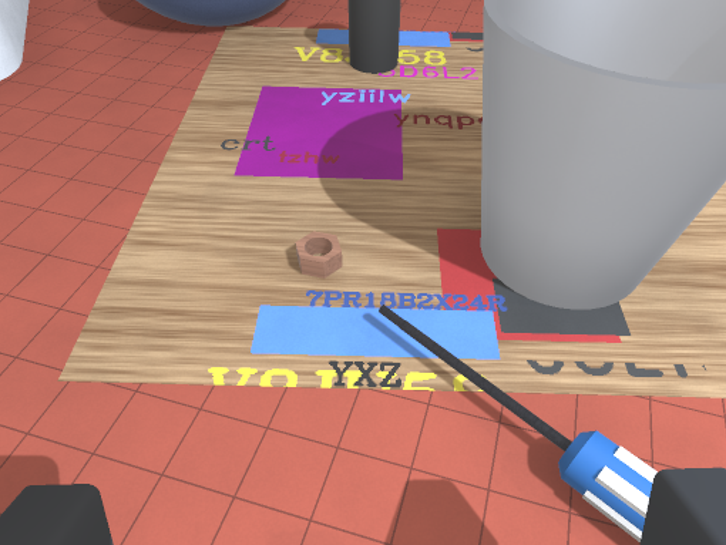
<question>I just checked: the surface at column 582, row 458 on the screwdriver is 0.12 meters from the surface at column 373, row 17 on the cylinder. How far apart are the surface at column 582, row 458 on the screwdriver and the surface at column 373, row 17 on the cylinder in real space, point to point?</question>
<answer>0.12 meters</answer>
